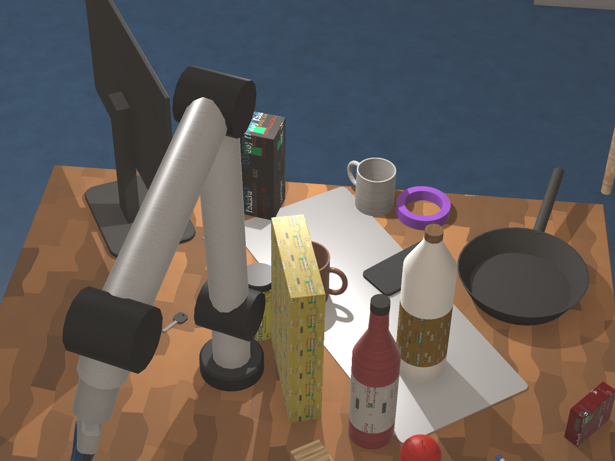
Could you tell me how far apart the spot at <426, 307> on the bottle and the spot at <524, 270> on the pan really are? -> Roughly 0.4 metres
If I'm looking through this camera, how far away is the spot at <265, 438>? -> Roughly 2.12 metres
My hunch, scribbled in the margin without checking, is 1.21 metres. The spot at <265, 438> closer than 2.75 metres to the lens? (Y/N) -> Y
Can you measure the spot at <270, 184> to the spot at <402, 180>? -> Roughly 1.2 metres
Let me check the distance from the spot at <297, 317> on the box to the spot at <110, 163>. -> Roughly 1.78 metres
